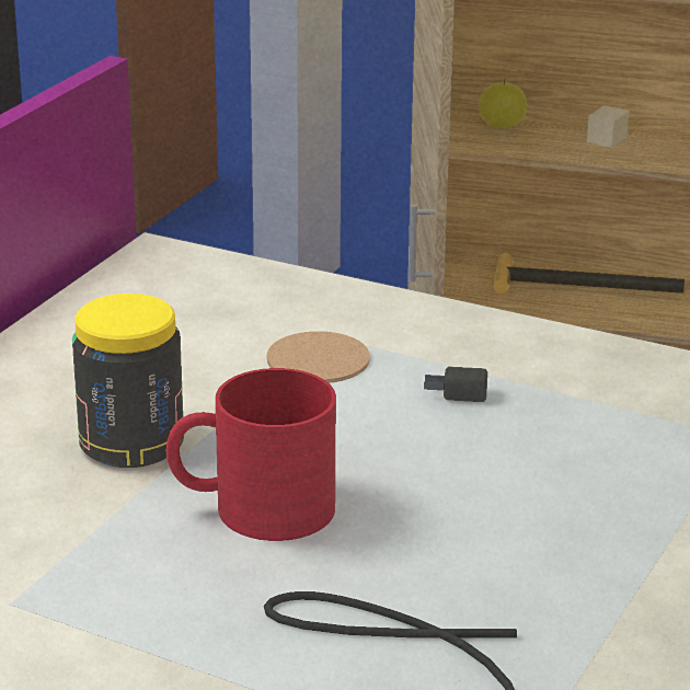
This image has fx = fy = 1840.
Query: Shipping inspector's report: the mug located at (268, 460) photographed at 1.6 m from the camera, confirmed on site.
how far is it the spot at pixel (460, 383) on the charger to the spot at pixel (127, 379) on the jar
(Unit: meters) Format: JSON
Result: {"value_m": 0.35}
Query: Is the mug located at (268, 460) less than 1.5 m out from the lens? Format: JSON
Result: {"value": false}
